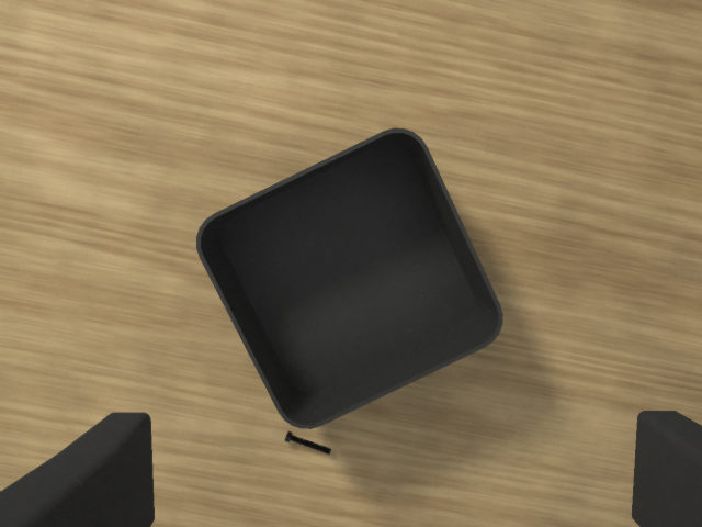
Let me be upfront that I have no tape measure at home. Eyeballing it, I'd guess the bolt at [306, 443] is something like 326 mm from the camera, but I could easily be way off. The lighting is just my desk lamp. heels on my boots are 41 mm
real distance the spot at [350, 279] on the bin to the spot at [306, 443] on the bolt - 123 mm
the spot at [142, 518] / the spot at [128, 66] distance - 379 mm
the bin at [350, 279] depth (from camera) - 437 mm
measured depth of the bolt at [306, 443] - 445 mm
